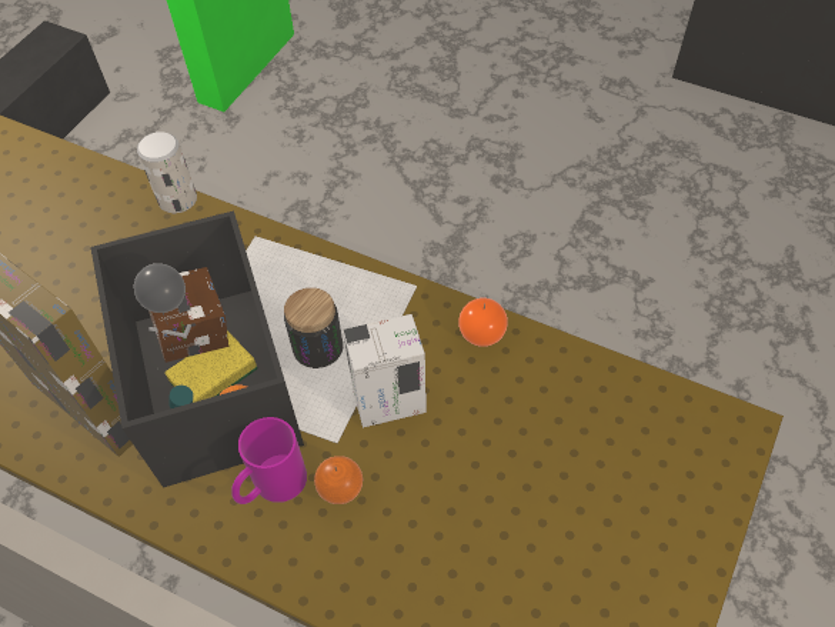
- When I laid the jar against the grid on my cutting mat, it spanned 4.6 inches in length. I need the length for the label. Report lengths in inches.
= 4.6
